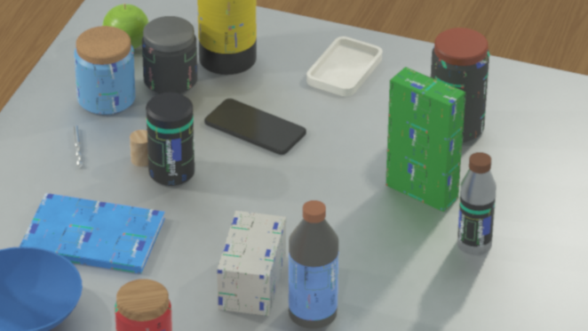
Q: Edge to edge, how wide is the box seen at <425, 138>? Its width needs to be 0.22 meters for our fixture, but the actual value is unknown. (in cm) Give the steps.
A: Distance from the camera: about 315.3 cm
Opposite edges: (387, 136), (461, 141)
Size in the image = sqrt((461 - 387)^2 + (141 - 136)^2) = 74 px
Focal length: about 2290 px
Physical size = distance from the camera * size in the image / focal length = 315.3 * 74 / 2290 = 10.2 cm
